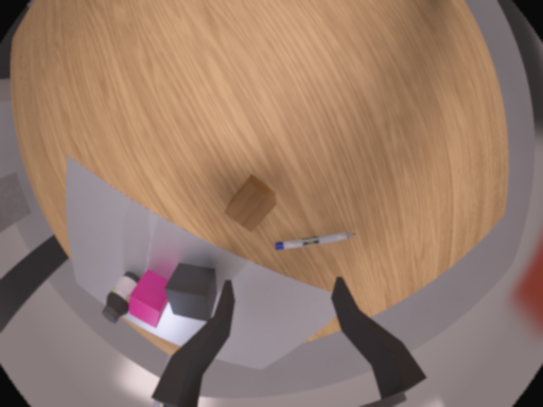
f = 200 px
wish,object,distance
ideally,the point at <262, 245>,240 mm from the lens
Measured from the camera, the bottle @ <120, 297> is 225 mm away.
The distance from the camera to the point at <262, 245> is 257 mm.
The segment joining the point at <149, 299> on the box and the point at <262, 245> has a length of 195 mm.
